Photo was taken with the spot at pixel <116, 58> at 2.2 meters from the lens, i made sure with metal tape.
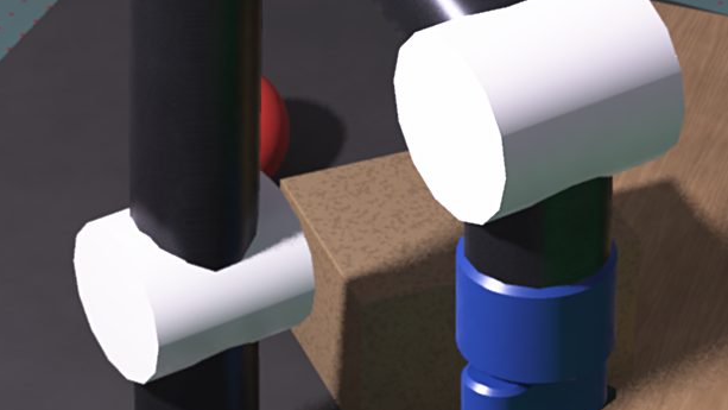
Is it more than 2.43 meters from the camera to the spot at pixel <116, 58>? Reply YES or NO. NO
